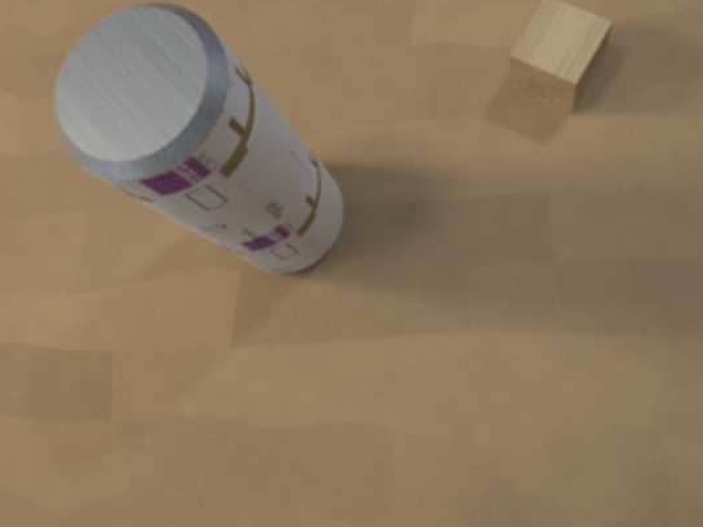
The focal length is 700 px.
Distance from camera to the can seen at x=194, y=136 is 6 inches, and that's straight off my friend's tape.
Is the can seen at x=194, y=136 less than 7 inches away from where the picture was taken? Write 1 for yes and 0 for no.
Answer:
1
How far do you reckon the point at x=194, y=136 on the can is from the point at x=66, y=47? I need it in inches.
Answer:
7 inches
